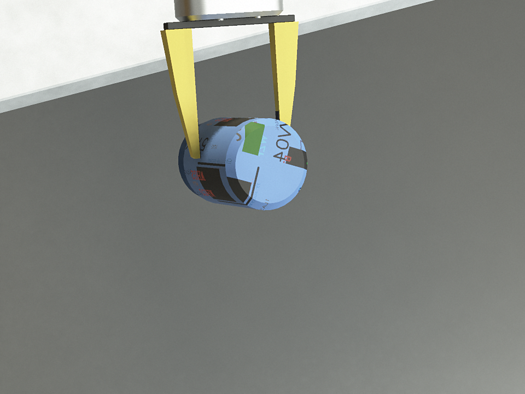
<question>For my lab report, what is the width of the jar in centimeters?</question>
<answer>The jar measures 7.2 cm across.</answer>
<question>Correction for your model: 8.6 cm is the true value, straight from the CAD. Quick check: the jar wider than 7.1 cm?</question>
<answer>yep</answer>
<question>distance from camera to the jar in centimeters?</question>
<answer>The z-distance from the camera to the jar is 139.3 cm.</answer>
